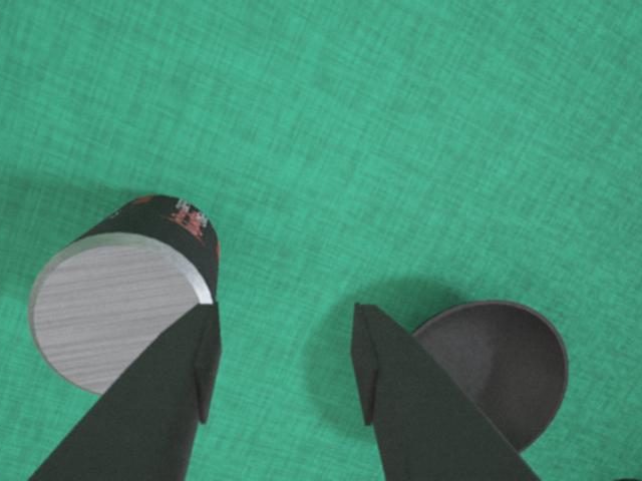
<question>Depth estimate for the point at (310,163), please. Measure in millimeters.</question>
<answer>275 millimetres</answer>
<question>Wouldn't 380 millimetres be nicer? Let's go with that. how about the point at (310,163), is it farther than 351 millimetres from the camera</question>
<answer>Nope</answer>
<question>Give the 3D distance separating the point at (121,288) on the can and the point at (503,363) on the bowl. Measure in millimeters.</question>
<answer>290 millimetres</answer>
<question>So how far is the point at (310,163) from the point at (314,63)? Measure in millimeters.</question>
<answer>60 millimetres</answer>
